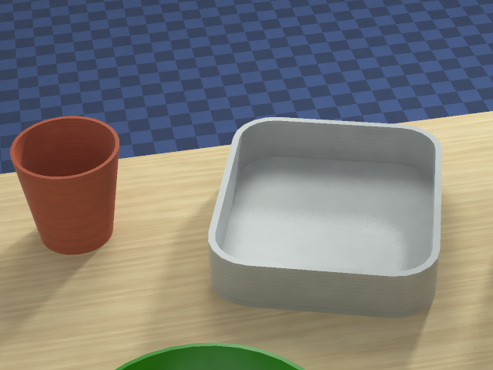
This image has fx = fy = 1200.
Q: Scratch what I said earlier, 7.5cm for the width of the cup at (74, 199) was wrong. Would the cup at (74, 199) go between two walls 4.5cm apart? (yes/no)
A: No
